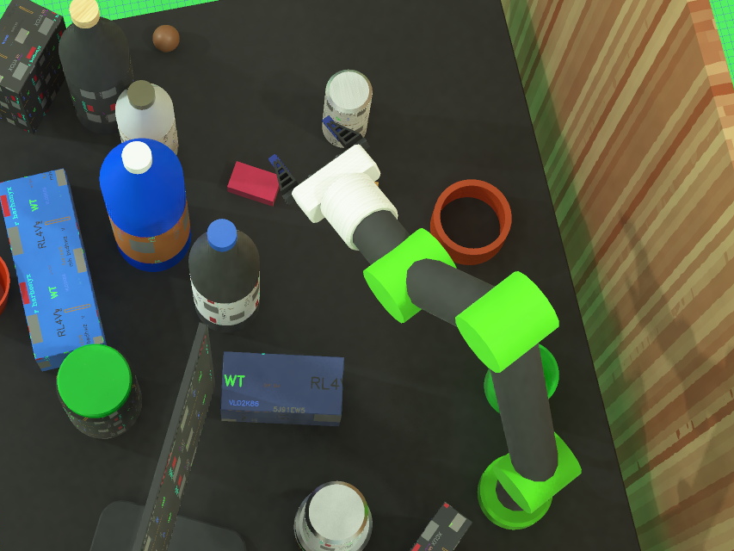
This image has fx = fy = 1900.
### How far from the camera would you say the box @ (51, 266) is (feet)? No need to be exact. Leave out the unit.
7

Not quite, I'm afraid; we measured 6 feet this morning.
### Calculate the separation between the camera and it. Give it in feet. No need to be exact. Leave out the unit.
6

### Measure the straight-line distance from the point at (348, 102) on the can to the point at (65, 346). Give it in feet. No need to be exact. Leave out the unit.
1

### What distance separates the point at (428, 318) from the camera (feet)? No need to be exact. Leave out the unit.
6

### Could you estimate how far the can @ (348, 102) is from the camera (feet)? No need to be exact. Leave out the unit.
6

